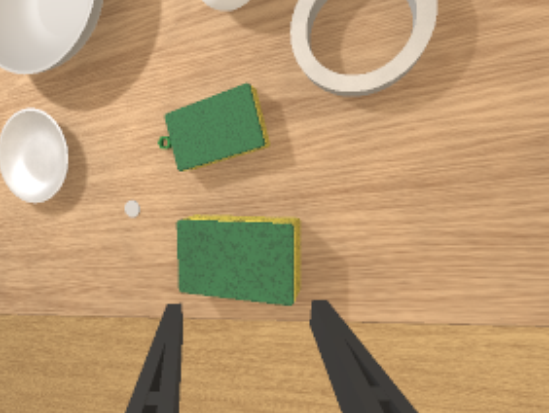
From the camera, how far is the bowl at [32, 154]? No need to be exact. 40 cm
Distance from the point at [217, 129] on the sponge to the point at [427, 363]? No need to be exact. 122 cm
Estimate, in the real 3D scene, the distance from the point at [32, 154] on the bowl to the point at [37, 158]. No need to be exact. 1 cm
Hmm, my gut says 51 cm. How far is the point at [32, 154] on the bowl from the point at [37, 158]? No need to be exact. 1 cm
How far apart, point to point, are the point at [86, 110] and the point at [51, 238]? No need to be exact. 16 cm
